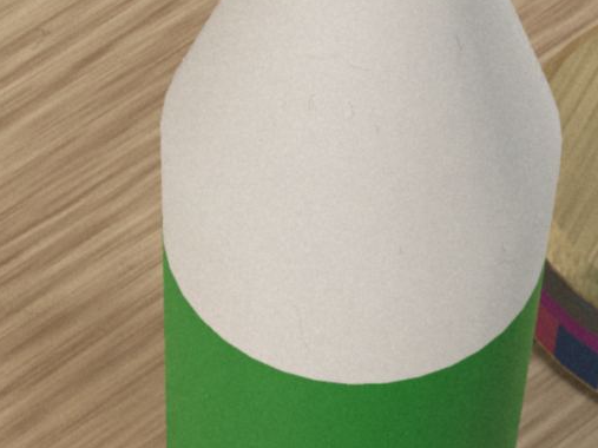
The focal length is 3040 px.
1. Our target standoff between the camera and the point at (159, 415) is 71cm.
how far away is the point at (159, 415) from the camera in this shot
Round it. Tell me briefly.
59cm.
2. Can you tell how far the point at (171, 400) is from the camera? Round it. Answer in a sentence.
The camera is 50cm from the point at (171, 400).
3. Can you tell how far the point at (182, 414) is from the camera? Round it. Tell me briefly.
Close to 49cm.
